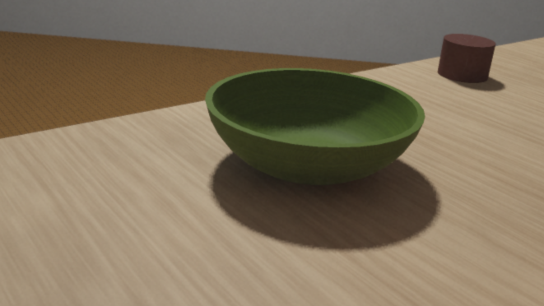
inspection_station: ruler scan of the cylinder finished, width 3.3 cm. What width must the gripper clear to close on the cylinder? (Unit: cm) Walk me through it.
Physical size ≈ 3.3 cm, as given
So the width is 3.3 cm.
